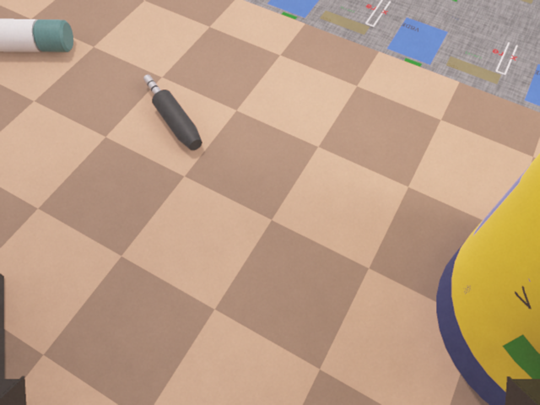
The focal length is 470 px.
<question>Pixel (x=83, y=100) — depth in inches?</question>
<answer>about 7.8 inches</answer>
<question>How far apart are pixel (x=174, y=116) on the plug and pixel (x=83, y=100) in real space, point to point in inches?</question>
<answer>about 1.8 inches</answer>
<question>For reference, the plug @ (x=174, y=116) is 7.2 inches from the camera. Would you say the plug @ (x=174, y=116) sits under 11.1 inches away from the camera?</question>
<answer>yes</answer>
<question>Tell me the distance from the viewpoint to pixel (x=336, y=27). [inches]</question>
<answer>about 47.8 inches</answer>
